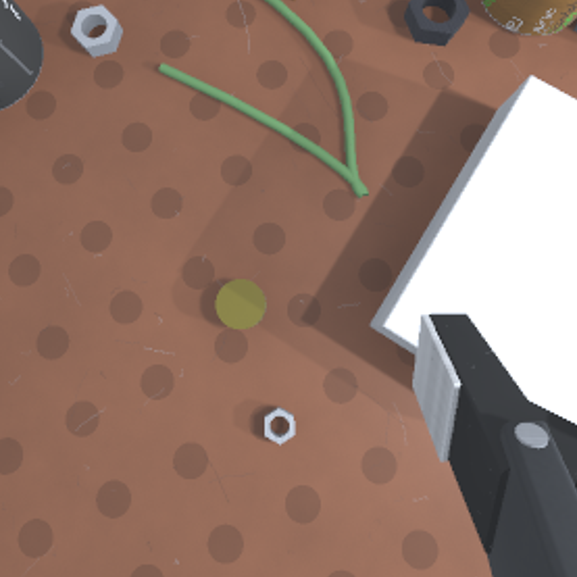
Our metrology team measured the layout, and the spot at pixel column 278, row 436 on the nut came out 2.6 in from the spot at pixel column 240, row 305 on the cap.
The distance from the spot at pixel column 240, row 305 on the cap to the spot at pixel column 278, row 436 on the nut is 2.6 in.
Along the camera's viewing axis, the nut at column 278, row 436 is 12 in out.
